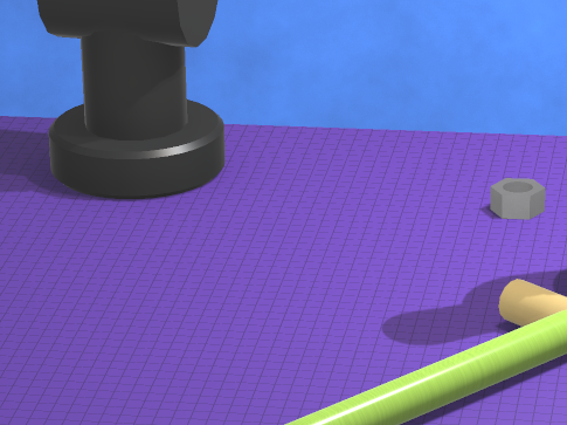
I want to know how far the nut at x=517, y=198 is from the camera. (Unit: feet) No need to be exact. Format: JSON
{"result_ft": 6}

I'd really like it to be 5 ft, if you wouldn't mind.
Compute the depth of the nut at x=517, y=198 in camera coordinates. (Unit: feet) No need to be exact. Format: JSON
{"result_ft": 6}

